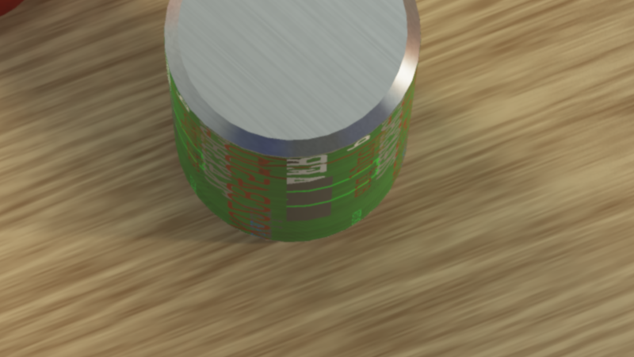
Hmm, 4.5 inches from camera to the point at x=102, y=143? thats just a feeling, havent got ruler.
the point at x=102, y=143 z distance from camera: 41.7 inches
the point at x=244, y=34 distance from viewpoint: 37.5 inches
